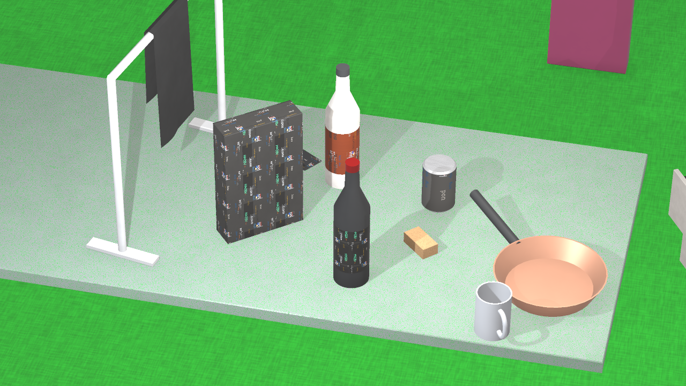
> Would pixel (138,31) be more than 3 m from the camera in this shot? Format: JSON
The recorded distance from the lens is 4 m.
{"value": true}
